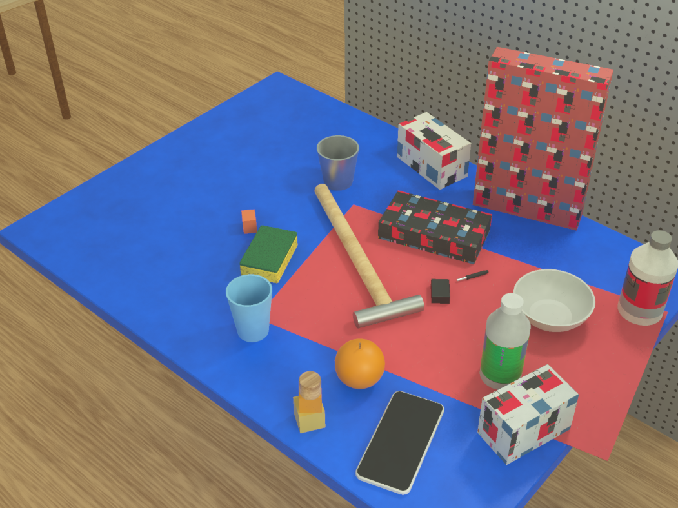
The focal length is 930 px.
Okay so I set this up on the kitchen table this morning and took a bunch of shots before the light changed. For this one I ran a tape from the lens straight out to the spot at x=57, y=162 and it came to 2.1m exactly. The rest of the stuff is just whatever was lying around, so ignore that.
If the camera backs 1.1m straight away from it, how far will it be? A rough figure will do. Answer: 3.2m
